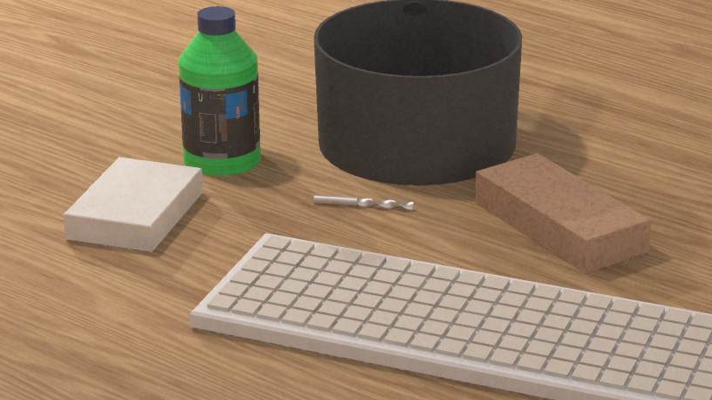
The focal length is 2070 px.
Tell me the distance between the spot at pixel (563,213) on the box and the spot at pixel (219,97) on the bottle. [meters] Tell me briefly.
About 0.29 m apart.
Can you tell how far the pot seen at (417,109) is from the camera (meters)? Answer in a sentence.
The camera is 1.63 m from the pot seen at (417,109).
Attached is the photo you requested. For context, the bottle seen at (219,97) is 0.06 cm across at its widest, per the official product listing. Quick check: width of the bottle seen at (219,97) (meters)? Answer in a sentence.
I think there's been a mix-up: it looks like 0.06 m, not 0.06 cm.
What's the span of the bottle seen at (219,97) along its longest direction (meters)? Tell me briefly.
0.14 m.
